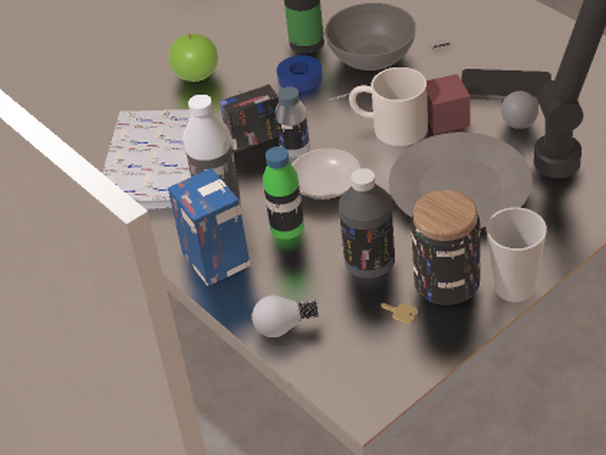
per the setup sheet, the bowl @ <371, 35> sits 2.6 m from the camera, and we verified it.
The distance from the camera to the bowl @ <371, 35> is 2.6 m.
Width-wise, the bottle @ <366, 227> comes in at 0.1 m.
